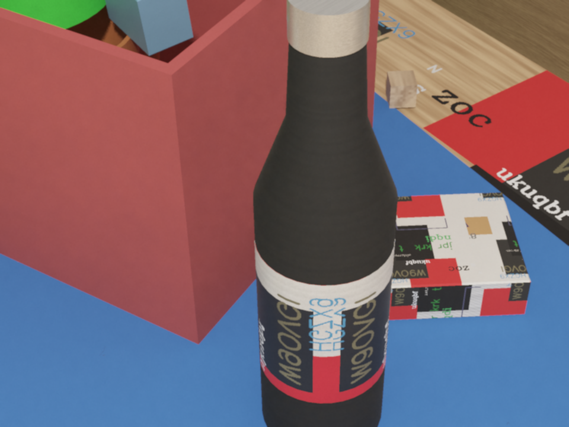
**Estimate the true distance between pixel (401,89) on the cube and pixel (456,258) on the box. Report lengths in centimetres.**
17.9 centimetres

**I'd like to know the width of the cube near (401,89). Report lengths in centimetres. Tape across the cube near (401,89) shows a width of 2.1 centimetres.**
2.1 centimetres

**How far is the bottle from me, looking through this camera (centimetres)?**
40.9 centimetres

